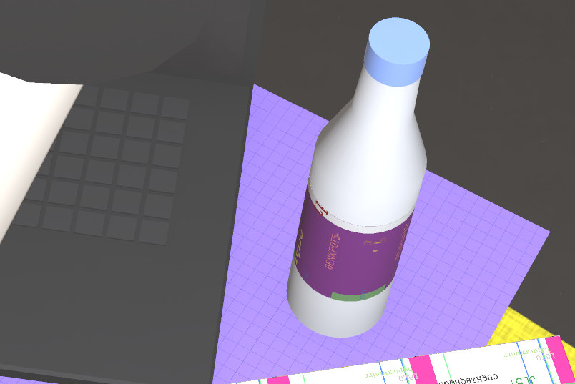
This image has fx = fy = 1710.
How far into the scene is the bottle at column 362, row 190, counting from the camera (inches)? Approx. 34.8 inches.
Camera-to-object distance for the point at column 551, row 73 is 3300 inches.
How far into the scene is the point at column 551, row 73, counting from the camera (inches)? I think there's been a mix-up: it looks like 78.2 inches, not 3300 inches.
